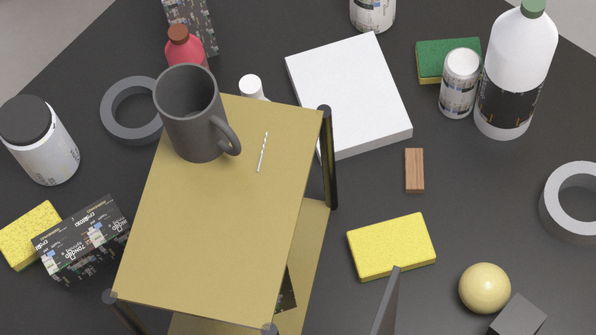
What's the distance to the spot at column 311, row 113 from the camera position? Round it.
117 cm
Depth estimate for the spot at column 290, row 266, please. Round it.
140 cm
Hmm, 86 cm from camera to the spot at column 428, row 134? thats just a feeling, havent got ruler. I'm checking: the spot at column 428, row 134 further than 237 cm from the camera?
no
